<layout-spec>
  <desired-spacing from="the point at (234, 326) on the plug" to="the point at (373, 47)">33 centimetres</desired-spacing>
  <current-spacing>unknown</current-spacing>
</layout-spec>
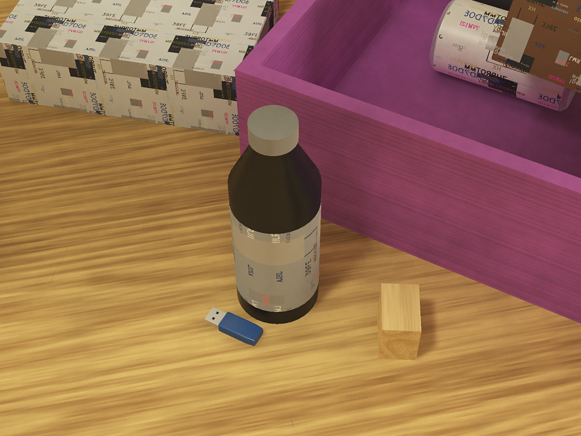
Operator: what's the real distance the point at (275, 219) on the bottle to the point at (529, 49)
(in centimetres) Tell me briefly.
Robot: About 22.2 cm, straight-line.
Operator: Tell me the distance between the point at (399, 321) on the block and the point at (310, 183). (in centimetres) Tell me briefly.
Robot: ~11.5 cm
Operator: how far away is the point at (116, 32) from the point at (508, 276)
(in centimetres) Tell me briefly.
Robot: Looks like 37.3 cm.
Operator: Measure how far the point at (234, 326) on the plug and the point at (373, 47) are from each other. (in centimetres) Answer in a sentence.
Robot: They're about 33.1 cm apart.
